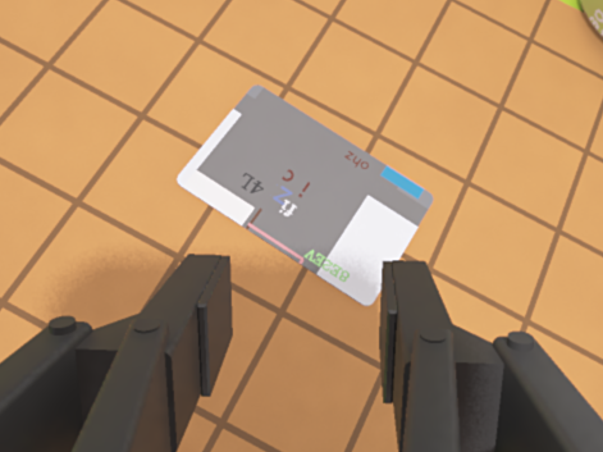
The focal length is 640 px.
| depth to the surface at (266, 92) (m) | 0.258 |
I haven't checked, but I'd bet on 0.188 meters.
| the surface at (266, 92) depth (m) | 0.258 |
